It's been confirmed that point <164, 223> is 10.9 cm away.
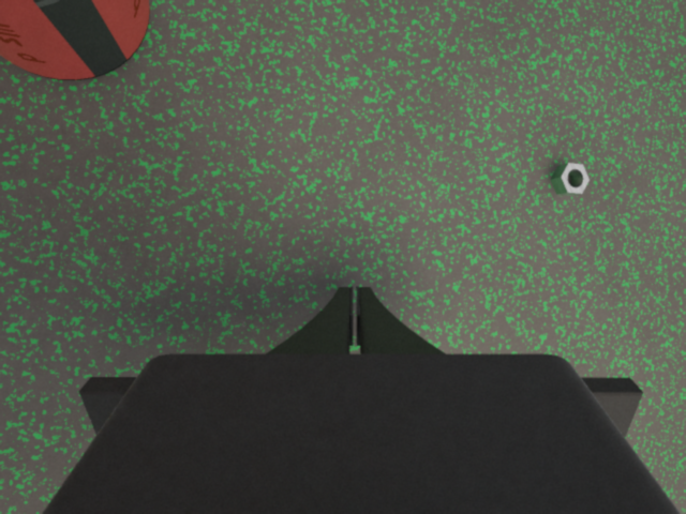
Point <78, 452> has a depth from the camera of 10.4 cm.
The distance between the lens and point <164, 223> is 10.9 cm.
